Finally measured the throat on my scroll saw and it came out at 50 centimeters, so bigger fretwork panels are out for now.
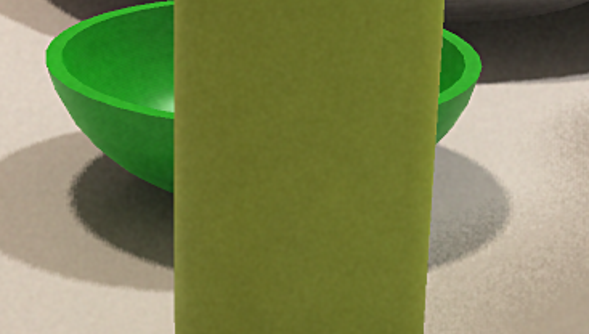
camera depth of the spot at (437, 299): 26 centimeters
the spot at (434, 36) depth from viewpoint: 22 centimeters
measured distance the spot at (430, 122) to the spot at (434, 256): 6 centimeters
